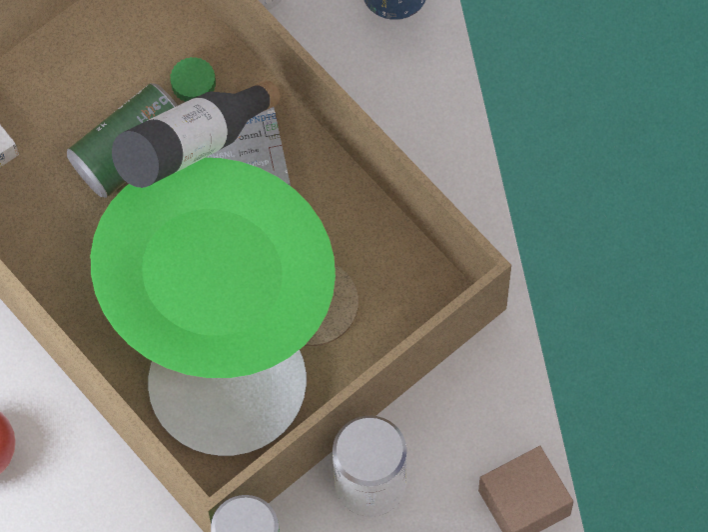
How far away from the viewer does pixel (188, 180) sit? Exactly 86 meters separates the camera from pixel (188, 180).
It looks closer to 2.57 meters, so I'd double-check that 86 meters.
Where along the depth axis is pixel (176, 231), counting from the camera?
Somewhere near 2.56 meters.
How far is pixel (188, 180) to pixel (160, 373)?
Somewhere around 0.2 meters.
